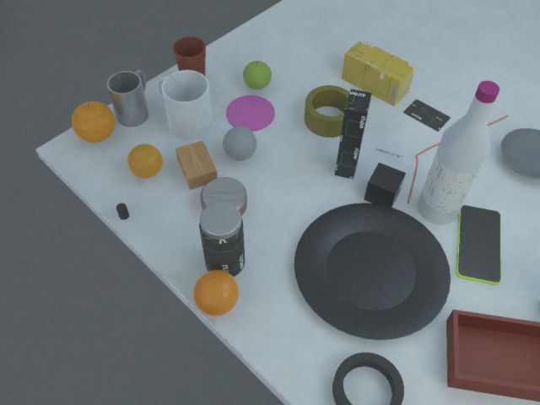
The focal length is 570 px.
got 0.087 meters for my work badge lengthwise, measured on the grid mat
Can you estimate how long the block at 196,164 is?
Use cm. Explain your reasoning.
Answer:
Depth ≈ 109.6 cm
Opposite edges: (188, 144), (205, 184)
Apparent size = √((205 - 188)² + (184 - 144)²) = 43 px
Physical size = depth × apparent size / focal length = 109.6 × 43 / 570 = 8.3 cm
